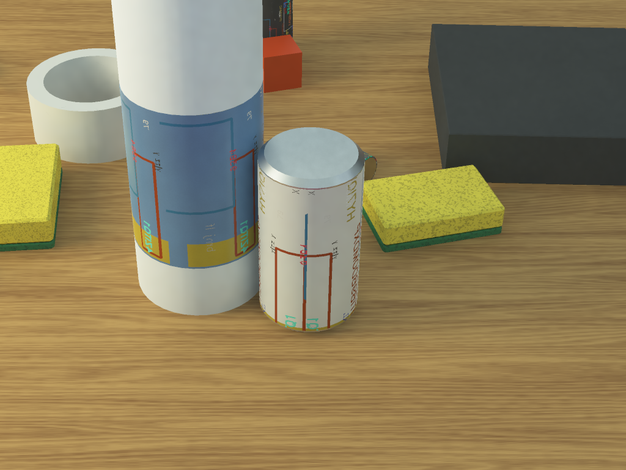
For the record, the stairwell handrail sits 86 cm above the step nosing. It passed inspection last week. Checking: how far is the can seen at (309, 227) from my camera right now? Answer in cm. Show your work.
Actual size ≈ 6.4 cm
Endpoints: (258, 229), (360, 229)
Apparent size = 360 − 258 = 102 px
Focal length ≈ 1120 px
Distance from the camera = focal length × actual size ÷ apparent size = 1120 × 6.4 ÷ 102 = 70.3 cm
